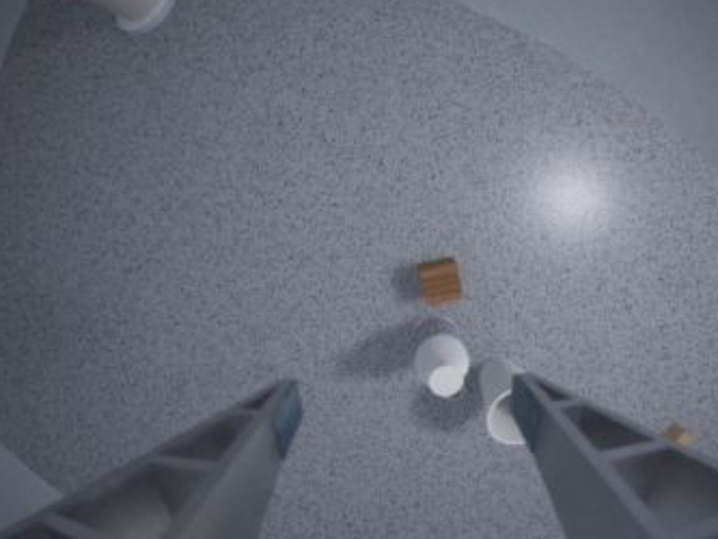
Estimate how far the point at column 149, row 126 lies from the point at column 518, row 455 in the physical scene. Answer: 650mm
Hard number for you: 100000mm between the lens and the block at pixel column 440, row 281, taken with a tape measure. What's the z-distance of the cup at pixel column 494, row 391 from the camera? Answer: 351mm
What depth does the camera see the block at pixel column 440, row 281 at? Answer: Roughly 378mm. The 100000mm figure must have the wrong number or unit.
